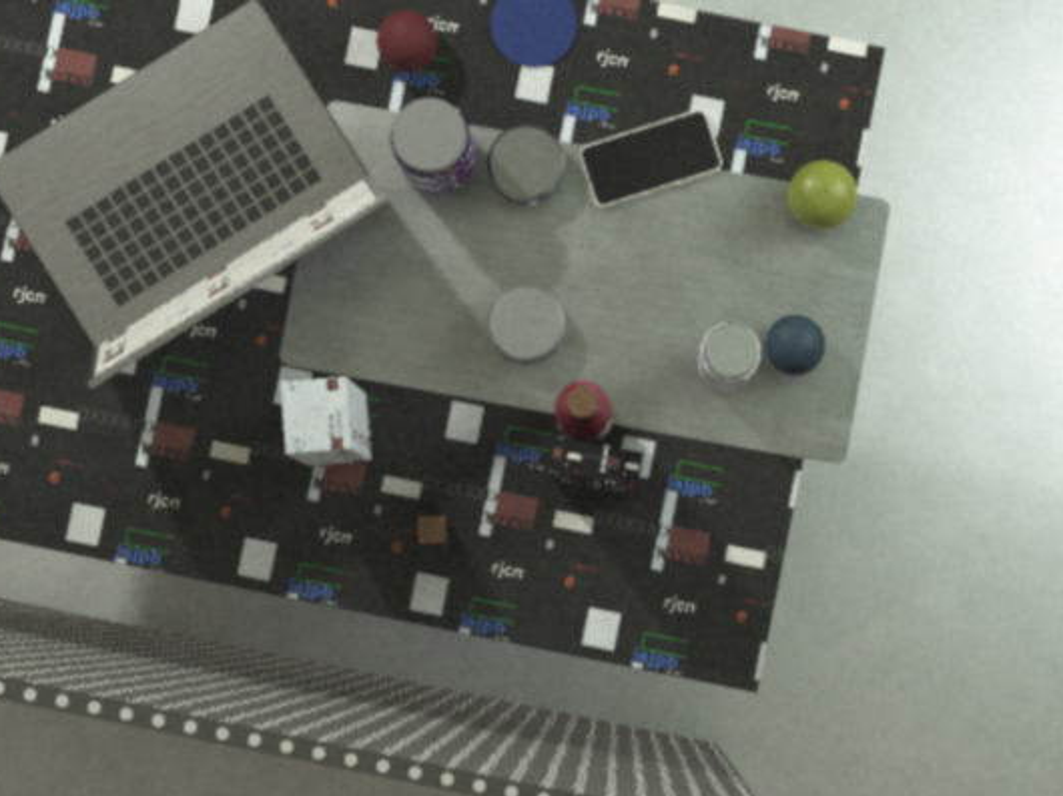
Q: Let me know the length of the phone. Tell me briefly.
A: around 0.14 m
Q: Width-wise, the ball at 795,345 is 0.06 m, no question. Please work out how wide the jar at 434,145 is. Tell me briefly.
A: 0.08 m wide.
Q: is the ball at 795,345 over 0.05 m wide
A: yep
